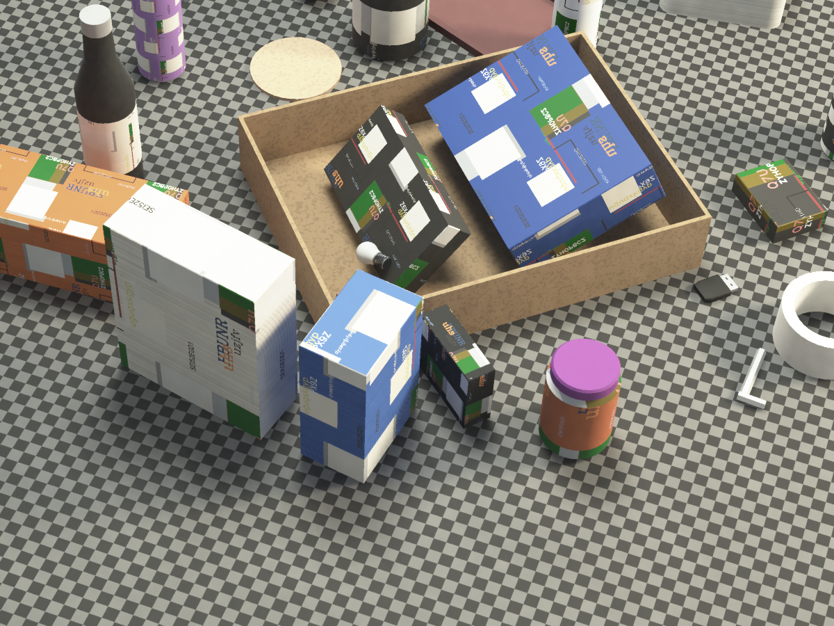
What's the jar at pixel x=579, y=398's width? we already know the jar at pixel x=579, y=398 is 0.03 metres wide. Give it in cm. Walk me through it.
Real size: about 3.0 cm (given)
No estimate is needed, so the answer is 3.0 cm.
